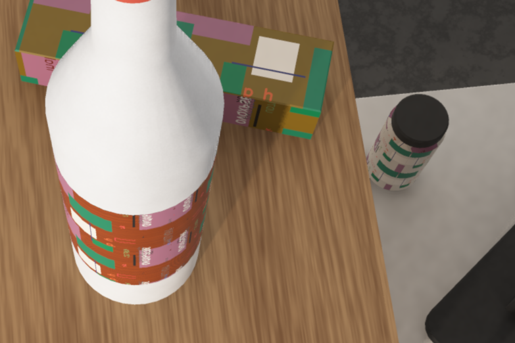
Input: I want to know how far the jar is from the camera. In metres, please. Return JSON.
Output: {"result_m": 1.017}
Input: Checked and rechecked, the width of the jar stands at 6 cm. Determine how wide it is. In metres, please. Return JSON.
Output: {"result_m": 0.06}
